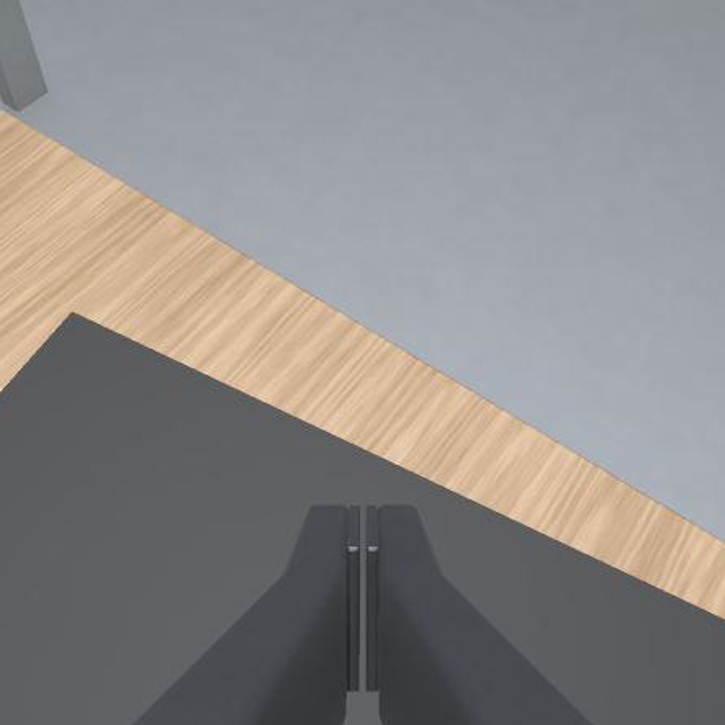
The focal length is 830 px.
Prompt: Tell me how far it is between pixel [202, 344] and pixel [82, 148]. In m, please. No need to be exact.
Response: 1.49

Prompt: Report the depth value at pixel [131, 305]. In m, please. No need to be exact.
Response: 0.34

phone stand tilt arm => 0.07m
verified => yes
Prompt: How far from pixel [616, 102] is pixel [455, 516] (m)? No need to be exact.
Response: 1.76

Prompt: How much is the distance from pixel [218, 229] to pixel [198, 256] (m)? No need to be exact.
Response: 1.25

